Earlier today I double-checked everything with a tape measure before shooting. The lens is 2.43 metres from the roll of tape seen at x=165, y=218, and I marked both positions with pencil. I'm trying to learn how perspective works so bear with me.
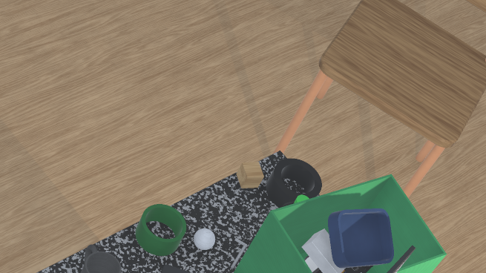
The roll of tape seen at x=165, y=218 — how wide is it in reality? 0.09 metres
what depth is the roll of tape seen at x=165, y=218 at 2.43 metres
